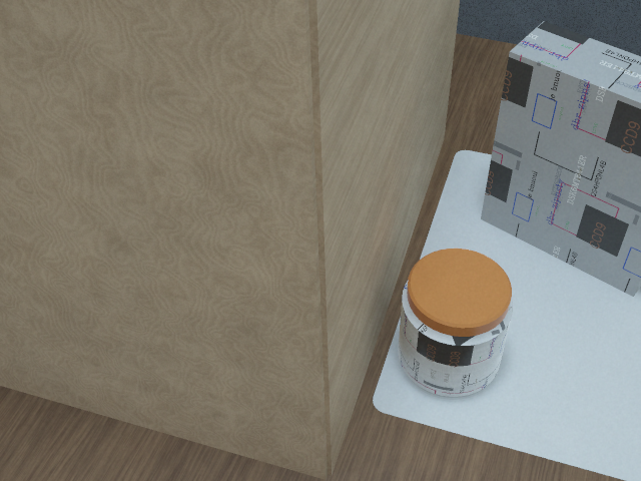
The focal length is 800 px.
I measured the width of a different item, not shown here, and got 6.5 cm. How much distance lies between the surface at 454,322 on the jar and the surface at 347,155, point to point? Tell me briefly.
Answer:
That's roughly 21.4 cm.
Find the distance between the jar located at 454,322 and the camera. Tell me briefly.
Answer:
It's about 60.3 cm away.
